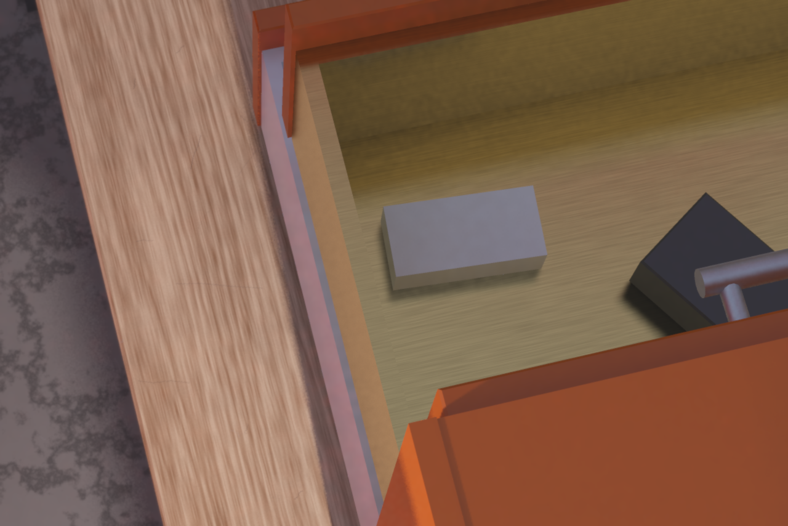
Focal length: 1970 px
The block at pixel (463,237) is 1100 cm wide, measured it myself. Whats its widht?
1100 cm can't be right. It looks like about 3.8 cm.
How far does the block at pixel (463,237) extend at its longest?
7.2 cm
